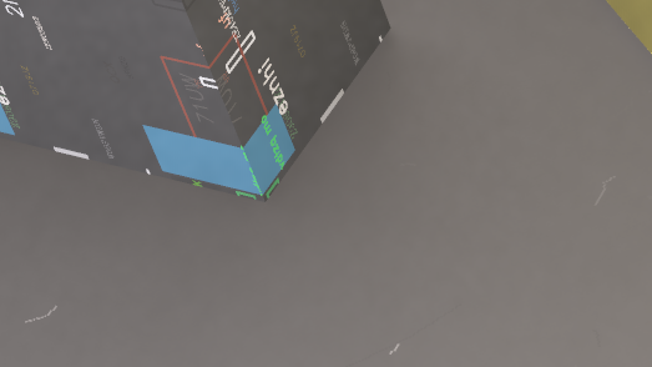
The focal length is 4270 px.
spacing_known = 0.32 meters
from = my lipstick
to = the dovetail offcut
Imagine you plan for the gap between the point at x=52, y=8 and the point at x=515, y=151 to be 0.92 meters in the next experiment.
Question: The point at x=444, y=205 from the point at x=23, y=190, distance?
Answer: 0.11 meters

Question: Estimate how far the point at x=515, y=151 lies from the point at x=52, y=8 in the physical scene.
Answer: 0.11 meters

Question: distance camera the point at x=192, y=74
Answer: 1 meter

